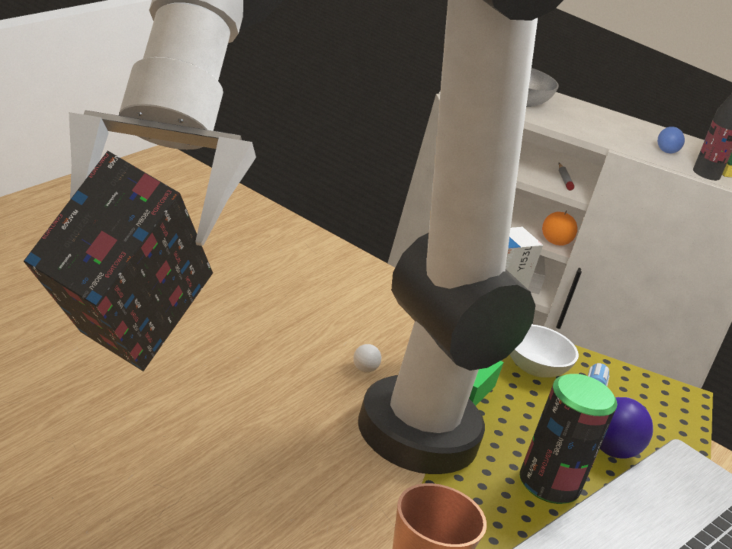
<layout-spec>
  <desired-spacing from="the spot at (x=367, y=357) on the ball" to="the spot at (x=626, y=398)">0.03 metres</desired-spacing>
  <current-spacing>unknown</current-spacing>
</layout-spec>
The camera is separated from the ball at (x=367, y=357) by 1.38 metres.
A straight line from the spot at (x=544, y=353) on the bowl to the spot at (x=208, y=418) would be 0.45 metres long.
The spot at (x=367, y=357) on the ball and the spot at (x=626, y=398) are 0.29 metres apart.
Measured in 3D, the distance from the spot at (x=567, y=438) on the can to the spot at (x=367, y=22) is 4.07 metres.
